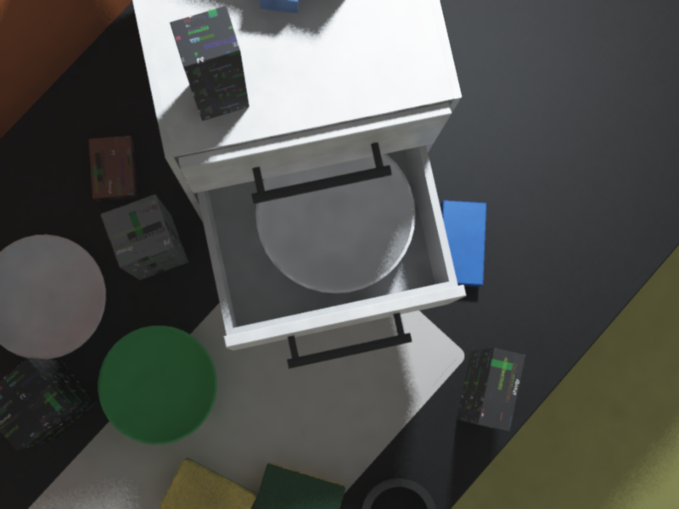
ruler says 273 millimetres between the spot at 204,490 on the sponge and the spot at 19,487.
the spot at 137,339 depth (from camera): 1691 millimetres.
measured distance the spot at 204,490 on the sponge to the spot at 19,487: 273 millimetres.
